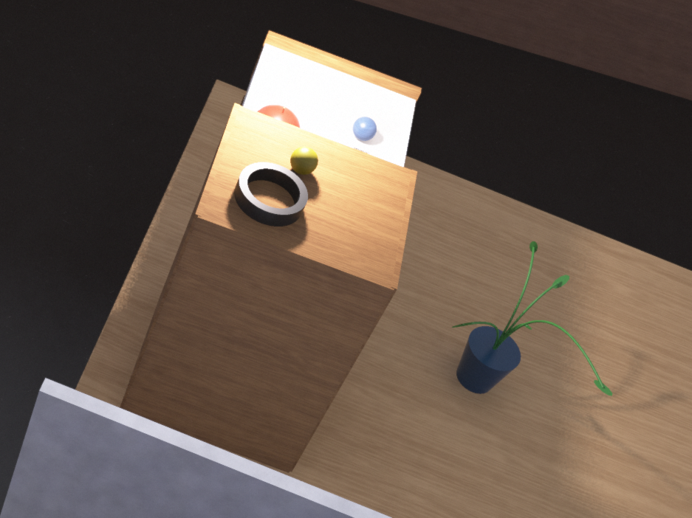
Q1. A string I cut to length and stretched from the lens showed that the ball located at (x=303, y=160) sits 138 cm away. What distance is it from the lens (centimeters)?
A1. The depth is 138 centimetres.

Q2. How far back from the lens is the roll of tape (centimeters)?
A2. It's 132 centimetres away.

